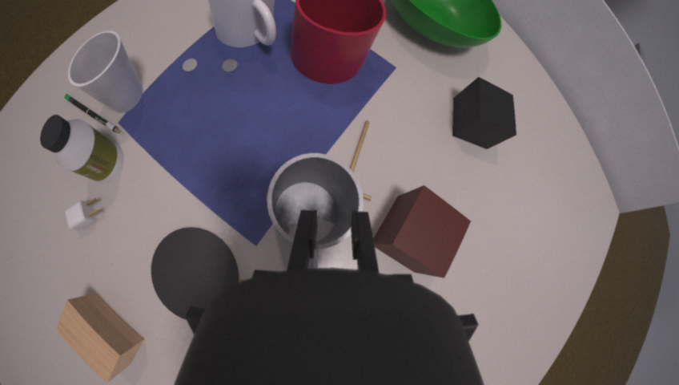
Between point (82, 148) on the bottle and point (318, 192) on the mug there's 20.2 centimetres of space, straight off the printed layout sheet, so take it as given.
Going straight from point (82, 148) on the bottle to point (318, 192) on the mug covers 20.2 centimetres.
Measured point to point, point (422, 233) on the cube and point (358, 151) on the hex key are 9.6 centimetres apart.
